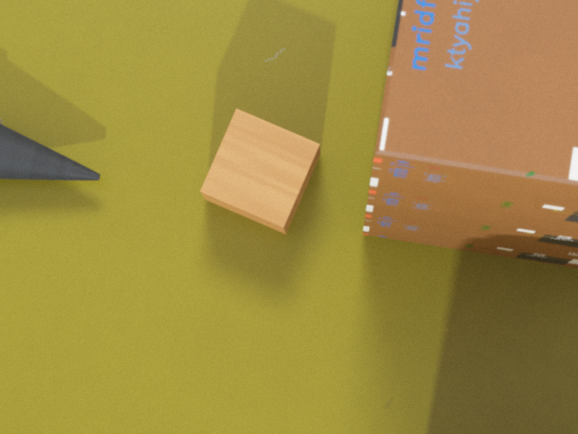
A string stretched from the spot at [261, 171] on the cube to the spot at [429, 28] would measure 7 inches.
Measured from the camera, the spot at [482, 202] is 17 inches away.
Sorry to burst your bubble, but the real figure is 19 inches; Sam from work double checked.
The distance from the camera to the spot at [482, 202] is 19 inches.
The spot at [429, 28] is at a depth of 17 inches.
